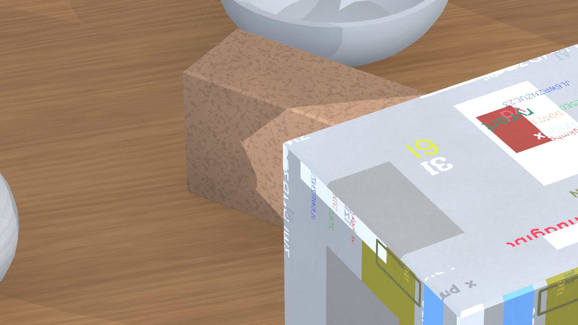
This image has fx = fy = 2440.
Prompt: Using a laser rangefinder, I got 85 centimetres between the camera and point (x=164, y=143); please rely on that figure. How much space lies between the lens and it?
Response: 85 centimetres

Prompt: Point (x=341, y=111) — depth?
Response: about 77.7 centimetres

